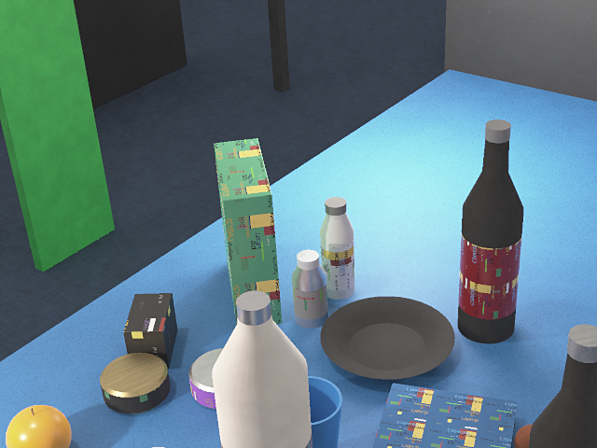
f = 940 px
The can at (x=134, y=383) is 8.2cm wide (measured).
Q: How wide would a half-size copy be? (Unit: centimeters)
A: 4.1
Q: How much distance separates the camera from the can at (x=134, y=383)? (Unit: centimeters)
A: 116.6
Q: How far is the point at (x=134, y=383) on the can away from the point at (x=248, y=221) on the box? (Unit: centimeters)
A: 24.9
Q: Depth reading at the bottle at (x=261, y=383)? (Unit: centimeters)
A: 82.9
